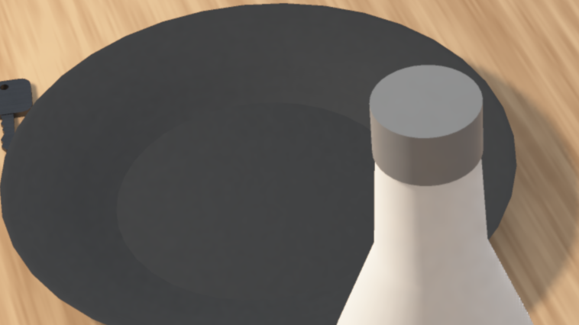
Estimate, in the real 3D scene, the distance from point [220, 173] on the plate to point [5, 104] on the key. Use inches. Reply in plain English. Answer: About 4.3 inches apart.
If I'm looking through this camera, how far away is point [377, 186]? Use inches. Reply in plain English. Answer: 22.9 inches.
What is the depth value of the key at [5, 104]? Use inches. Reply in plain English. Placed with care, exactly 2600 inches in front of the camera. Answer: It looks closer to 36.9 inches, so I'd double-check that 2600 inches.
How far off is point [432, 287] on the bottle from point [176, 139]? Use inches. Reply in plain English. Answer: Estimated: 13.1 inches.
